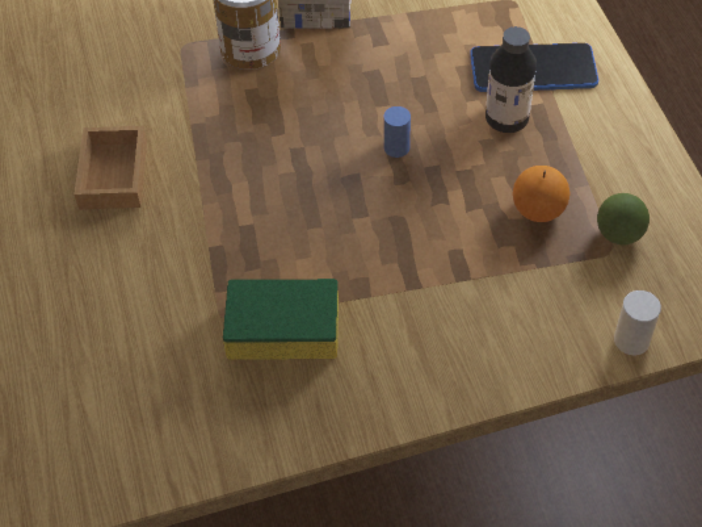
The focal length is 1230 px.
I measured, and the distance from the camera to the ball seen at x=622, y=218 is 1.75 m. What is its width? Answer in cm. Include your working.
Distance from the camera ≈ 175.0 cm (as stated)
Edges: (597, 218), (648, 218)
Apparent span = 648 − 597 = 51 px
Actual span = distance from the camera × apparent span ÷ focal length = 175.0 × 51 ÷ 1230 = 7.3 cm
